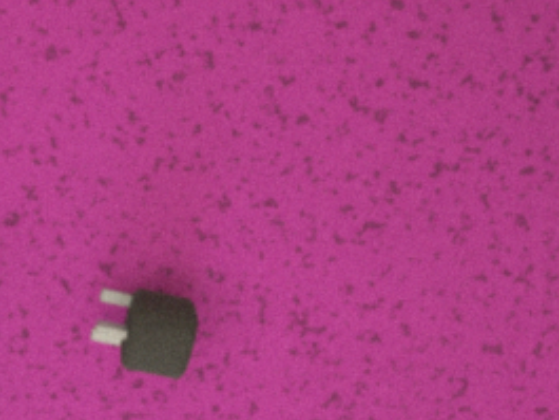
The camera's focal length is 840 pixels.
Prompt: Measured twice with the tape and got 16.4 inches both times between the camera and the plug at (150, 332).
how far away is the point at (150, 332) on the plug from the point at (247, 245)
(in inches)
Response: 3

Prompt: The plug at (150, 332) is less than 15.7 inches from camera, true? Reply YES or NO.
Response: NO.

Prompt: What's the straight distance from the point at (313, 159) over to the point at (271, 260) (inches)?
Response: 2.3

